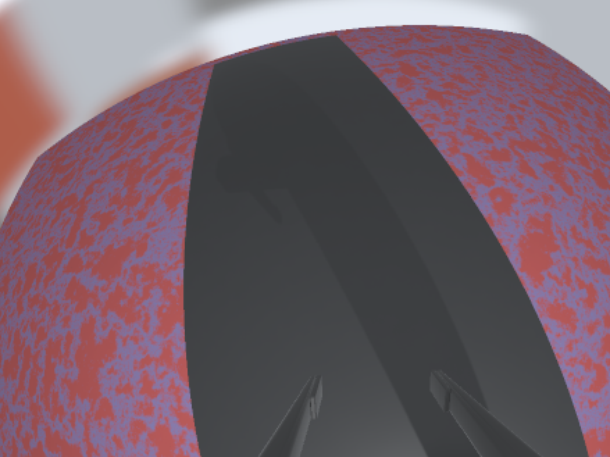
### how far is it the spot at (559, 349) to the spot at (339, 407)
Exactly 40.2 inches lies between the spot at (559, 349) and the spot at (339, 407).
You said it's 40.2 inches.

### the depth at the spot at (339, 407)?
10.4 inches.

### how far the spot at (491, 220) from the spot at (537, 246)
I get 9.5 inches.

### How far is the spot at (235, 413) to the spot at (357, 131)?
I get 19.2 inches.

